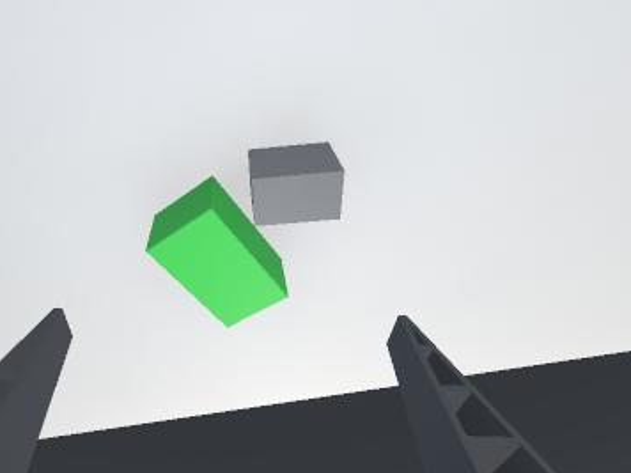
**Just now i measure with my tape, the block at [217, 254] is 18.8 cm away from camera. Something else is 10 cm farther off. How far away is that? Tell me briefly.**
That comes to 28.8 cm.

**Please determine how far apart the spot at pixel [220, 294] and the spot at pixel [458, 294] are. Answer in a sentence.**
The straight-line distance between the spot at pixel [220, 294] and the spot at pixel [458, 294] is 15.9 cm.

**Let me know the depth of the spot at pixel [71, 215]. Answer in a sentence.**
Measured from the camera, the spot at pixel [71, 215] is 19.6 cm away.

